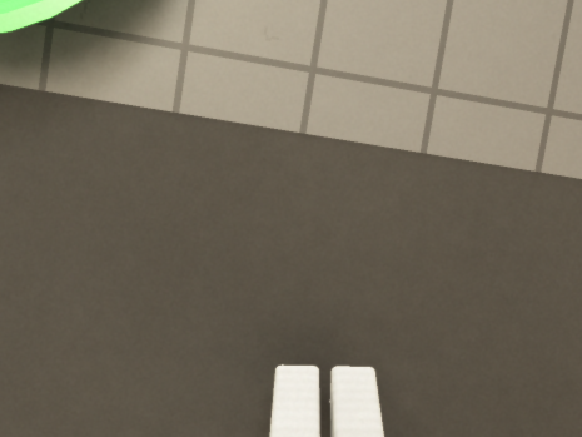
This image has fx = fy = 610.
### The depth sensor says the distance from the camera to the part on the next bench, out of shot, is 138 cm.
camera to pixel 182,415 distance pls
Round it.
13 cm.

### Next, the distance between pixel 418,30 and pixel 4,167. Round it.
9 cm.

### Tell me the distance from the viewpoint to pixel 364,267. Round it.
13 cm.

